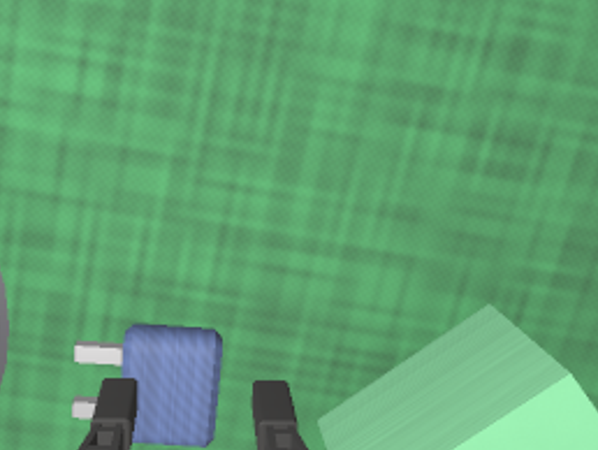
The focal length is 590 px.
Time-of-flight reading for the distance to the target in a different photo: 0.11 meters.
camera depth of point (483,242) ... 0.22 meters.
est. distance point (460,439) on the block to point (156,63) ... 0.15 meters.
